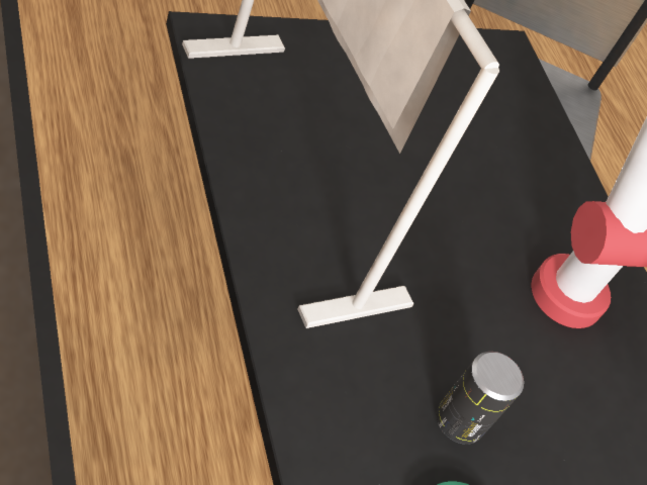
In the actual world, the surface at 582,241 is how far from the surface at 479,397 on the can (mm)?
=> About 294 millimeters.
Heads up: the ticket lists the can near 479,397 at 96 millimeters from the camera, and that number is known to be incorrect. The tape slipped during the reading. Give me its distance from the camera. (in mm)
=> About 1187 millimeters.
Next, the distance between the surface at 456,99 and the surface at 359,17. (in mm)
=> About 495 millimeters.
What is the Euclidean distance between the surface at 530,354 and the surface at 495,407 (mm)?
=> About 215 millimeters.
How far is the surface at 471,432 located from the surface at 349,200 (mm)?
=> About 393 millimeters.
